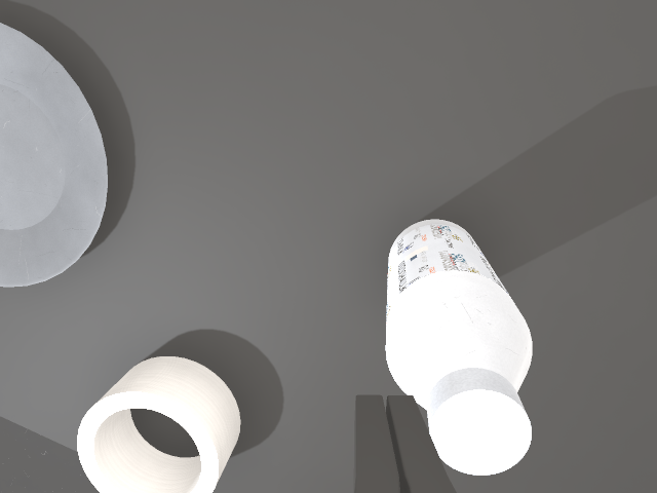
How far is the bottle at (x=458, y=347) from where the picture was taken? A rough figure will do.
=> Roughly 0.17 m from the viewpoint.
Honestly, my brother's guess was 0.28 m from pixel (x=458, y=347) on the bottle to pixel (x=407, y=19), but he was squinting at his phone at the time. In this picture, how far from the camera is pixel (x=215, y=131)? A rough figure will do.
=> 0.31 m.
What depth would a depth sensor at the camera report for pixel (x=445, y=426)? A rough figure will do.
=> I'd estimate 0.15 m.
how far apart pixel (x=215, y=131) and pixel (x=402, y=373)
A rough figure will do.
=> Somewhere around 0.2 m.
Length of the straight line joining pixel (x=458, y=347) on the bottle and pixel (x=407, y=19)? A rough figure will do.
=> Roughly 0.2 m.
